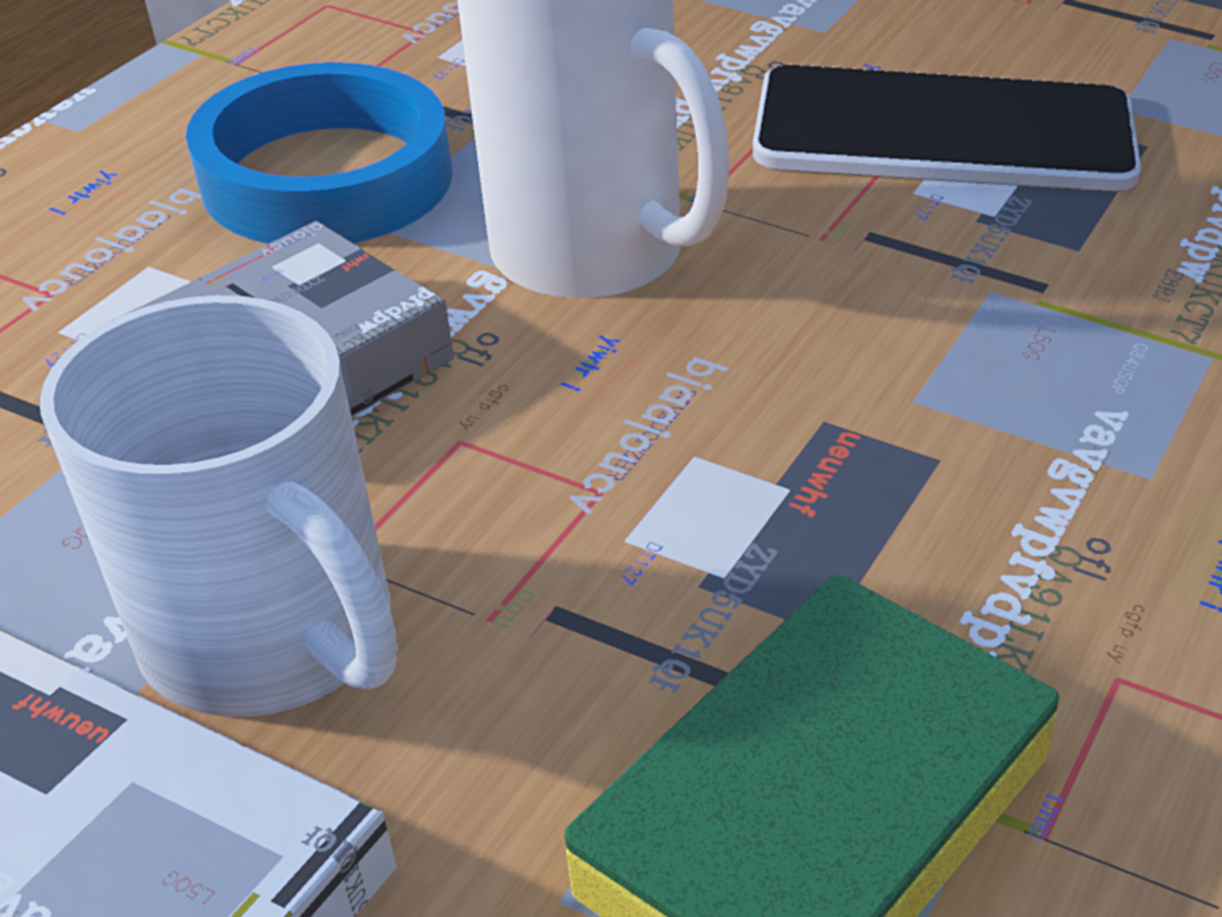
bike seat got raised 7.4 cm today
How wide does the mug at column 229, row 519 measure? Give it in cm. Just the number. 6.8
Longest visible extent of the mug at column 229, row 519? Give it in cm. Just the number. 11.3
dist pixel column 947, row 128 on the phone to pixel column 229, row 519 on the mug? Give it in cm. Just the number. 37.1
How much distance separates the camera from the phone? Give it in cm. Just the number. 67
